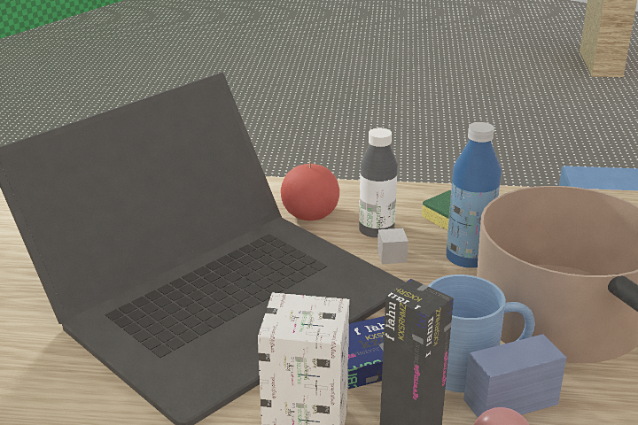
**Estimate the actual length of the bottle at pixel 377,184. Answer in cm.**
15.1

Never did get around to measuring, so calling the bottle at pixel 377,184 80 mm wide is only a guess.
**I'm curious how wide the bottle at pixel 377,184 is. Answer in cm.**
4.8

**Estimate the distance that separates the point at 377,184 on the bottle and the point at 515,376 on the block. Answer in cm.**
37

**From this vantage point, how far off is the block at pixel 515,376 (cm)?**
86.2

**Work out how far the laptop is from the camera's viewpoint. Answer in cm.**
113.1

